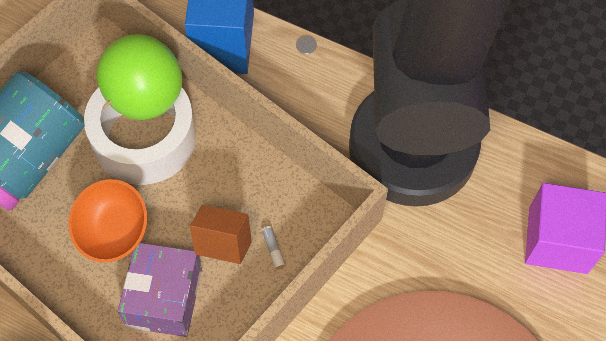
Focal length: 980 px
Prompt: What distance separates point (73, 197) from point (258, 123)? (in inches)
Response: It's about 8 inches.

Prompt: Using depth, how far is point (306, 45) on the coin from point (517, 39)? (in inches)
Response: It comes to 46.2 inches.

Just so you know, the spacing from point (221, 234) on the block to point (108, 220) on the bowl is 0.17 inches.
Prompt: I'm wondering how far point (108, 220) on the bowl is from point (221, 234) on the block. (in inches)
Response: It looks closer to 4.9 inches, so I'd double-check that 0.17 inches.

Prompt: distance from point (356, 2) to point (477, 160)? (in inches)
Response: Looks like 49 inches.

